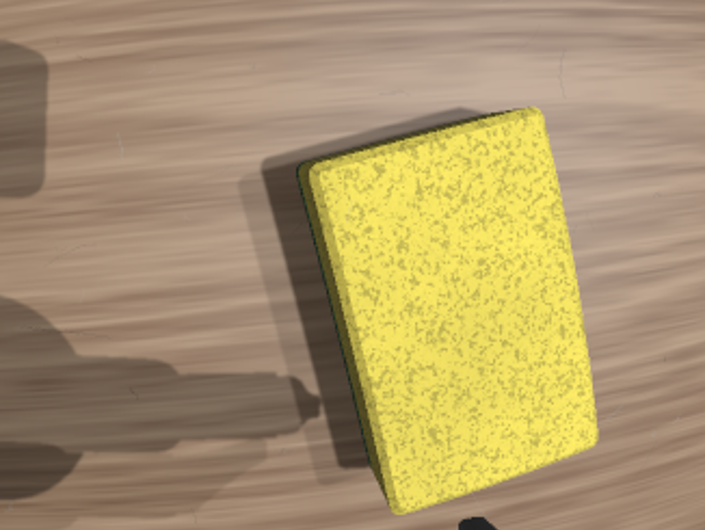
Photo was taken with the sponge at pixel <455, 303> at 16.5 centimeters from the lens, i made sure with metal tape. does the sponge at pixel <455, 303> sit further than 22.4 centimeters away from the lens nope
